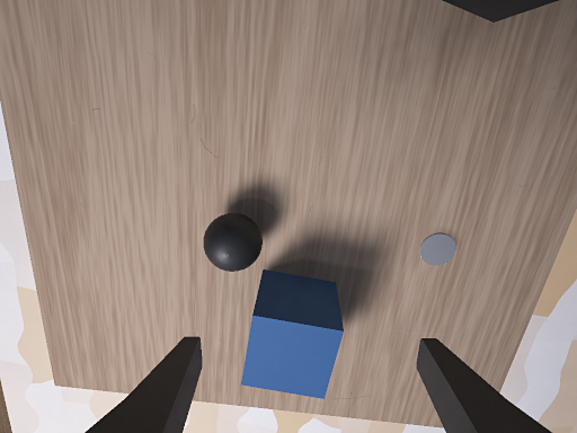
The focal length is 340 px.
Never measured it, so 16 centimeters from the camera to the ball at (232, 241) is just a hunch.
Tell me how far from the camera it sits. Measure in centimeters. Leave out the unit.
21.5
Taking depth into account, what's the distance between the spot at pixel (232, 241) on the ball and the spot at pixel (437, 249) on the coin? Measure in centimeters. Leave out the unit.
14.8
